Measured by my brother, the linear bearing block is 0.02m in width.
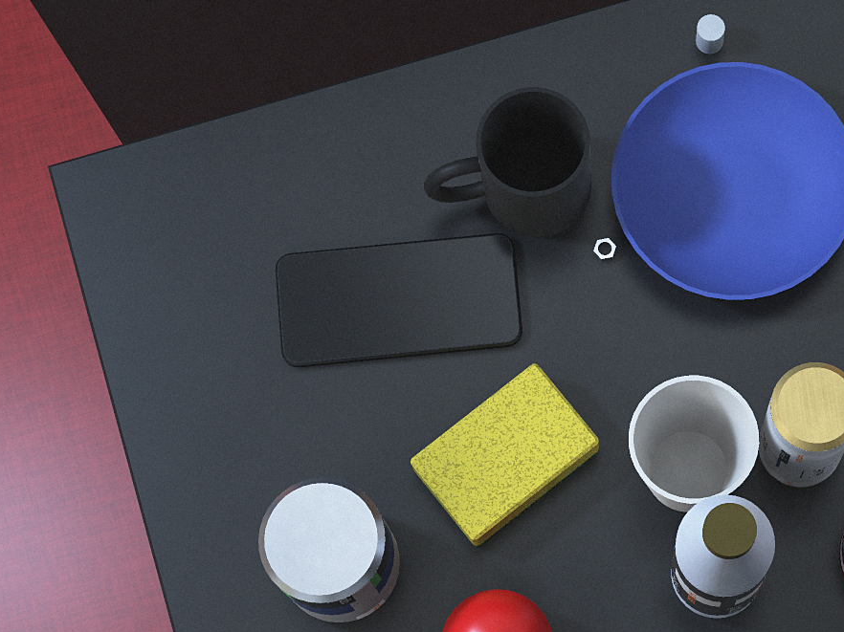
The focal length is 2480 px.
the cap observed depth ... 1.6m
